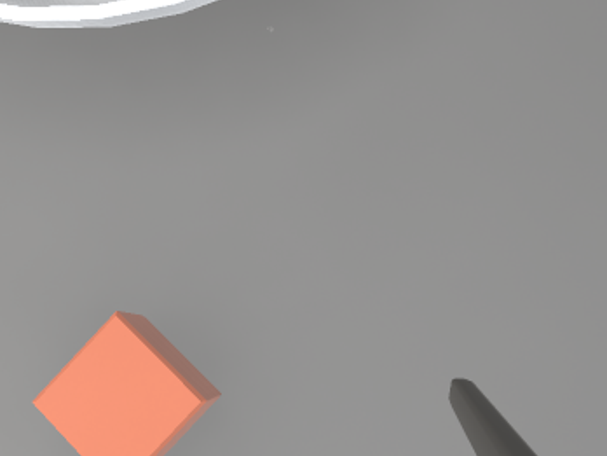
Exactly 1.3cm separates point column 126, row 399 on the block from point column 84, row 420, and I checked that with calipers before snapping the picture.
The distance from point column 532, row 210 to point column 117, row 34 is 14.3cm.
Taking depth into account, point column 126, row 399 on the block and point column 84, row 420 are 1.3cm apart.
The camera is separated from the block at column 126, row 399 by 20.3cm.
